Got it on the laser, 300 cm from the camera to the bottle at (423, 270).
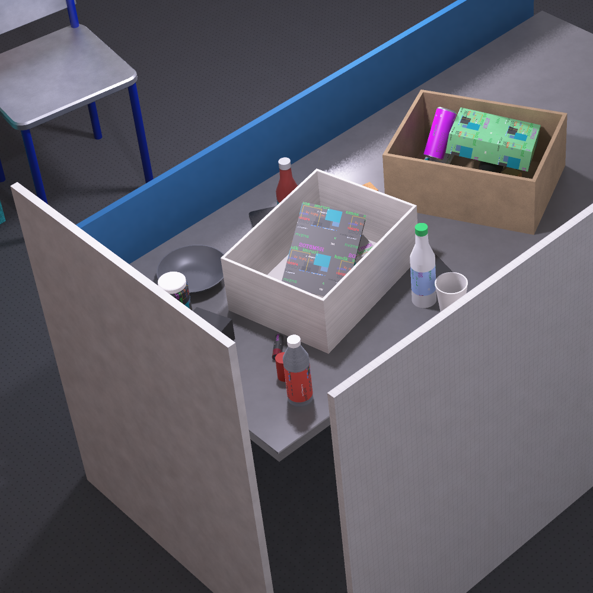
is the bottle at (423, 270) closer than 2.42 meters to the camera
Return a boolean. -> False
